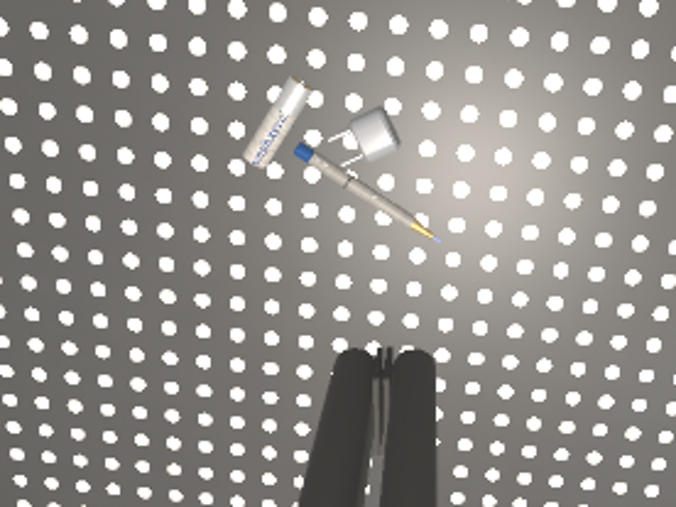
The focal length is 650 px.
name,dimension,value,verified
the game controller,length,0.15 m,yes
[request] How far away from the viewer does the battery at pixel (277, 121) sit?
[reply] 0.448 m
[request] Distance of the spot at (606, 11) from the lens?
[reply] 0.405 m
